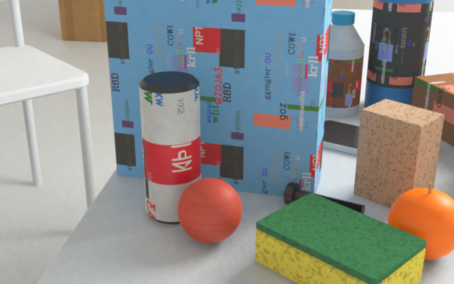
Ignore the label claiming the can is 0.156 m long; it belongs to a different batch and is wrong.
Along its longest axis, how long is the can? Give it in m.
0.139 m
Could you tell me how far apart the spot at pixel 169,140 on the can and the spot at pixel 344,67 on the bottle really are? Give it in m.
0.342 m
